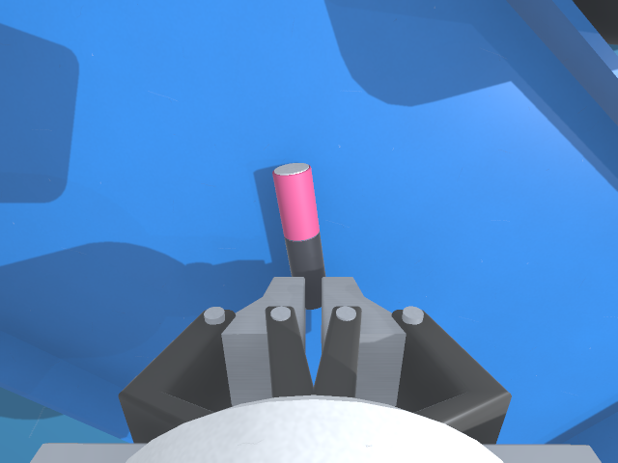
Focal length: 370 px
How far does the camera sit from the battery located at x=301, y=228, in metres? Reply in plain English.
That's 0.102 m.
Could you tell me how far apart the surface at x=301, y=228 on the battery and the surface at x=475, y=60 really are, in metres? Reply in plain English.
About 0.061 m apart.
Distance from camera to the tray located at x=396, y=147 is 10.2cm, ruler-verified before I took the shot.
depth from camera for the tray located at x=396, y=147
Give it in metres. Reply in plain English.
0.102 m, going by the figure you gave.
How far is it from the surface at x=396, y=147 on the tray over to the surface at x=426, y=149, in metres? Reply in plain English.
I get 0.008 m.
